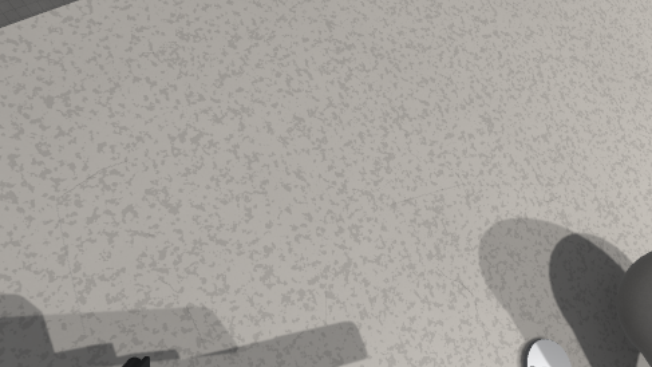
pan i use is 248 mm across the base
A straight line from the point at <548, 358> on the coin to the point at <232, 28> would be 164 mm long.
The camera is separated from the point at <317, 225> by 170 mm.
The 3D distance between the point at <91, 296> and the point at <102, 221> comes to 21 mm.
